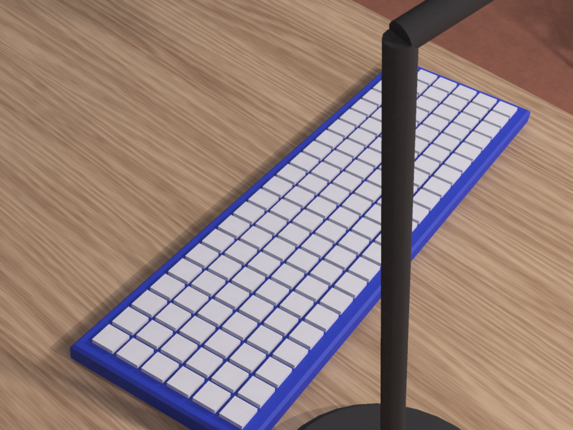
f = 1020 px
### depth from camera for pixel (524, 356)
66.8 centimeters

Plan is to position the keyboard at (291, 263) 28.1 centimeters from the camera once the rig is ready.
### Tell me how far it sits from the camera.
69.1 centimeters

